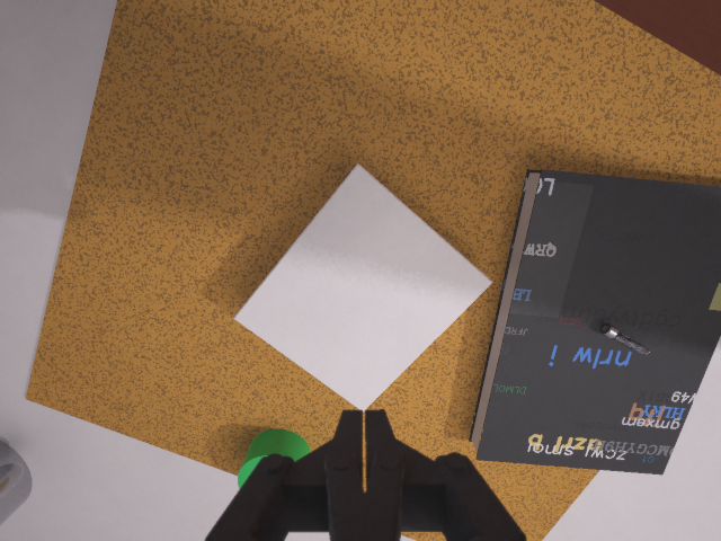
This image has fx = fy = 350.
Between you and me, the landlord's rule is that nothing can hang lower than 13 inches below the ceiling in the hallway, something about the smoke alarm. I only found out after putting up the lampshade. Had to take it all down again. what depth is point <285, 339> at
It's about 8.3 inches away.
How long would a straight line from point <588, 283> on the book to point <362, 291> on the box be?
It's about 5.3 inches.
